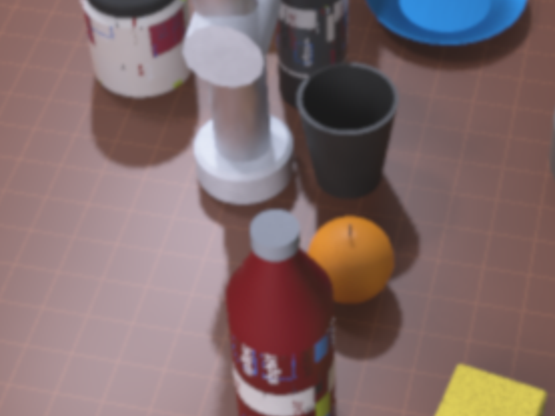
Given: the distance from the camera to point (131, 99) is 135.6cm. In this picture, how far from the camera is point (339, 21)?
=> 126.9cm.
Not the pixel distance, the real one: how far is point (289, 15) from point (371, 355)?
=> 30.2cm.
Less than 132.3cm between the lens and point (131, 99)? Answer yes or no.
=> No.
